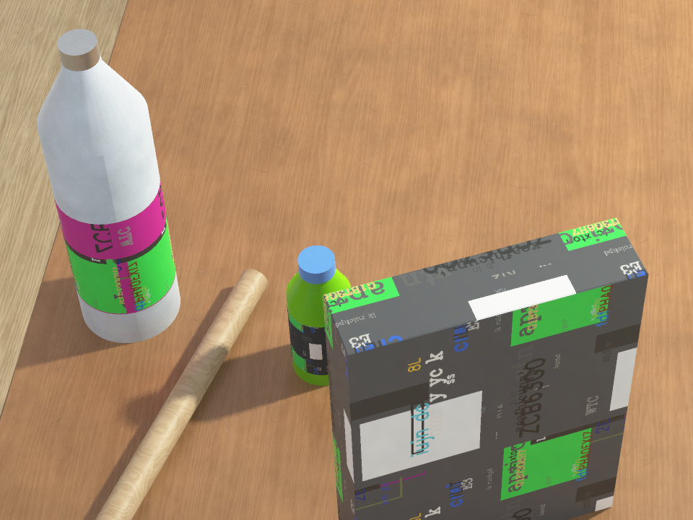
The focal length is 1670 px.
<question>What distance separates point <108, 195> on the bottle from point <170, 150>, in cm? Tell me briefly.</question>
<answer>That's roughly 30 cm.</answer>
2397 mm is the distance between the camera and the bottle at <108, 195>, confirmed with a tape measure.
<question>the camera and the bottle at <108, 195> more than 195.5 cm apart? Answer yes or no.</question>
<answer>yes</answer>
